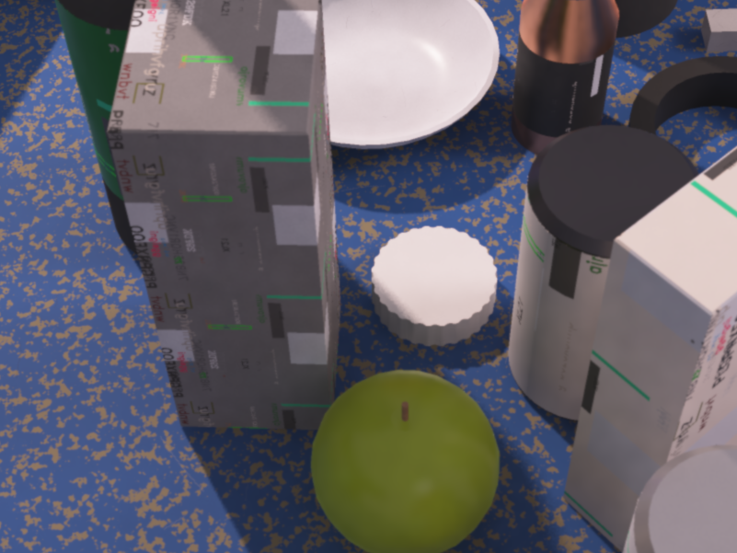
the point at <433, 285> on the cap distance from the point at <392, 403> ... 10.9 centimeters
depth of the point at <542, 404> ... 58.4 centimeters
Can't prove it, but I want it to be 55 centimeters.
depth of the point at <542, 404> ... 58.4 centimeters
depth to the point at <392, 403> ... 51.6 centimeters
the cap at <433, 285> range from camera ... 61.4 centimeters
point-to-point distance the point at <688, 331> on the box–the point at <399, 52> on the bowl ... 33.7 centimeters
